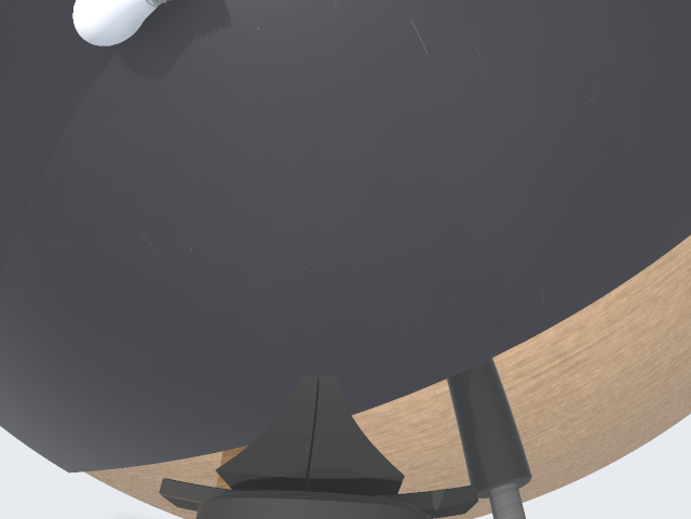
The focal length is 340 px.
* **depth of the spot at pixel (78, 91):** 11 cm.
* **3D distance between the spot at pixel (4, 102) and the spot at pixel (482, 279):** 29 cm.
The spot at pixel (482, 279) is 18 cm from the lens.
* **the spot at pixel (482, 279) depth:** 18 cm.
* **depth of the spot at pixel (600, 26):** 10 cm.
